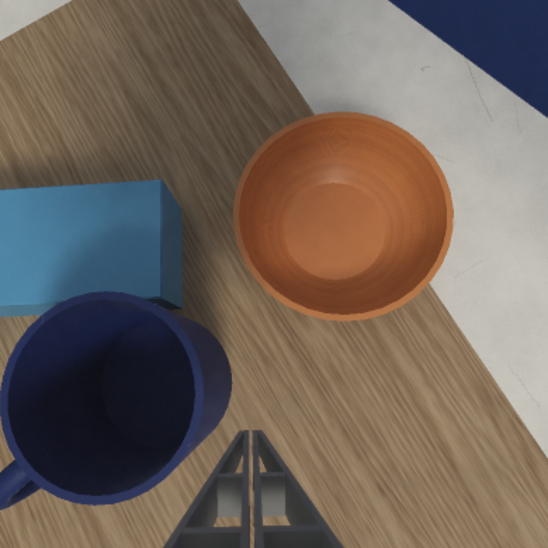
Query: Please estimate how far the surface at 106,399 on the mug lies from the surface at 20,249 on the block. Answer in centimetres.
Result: ~8.8 cm
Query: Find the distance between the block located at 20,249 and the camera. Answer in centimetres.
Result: Somewhere near 19.8 cm.
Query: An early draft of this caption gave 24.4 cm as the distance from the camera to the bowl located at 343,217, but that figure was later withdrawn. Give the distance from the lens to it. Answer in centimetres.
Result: Around 23.8 cm.
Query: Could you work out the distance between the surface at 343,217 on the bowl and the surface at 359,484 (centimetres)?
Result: Roughly 14 cm.
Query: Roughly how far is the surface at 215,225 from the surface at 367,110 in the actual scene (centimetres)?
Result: Estimated: 11.1 cm.
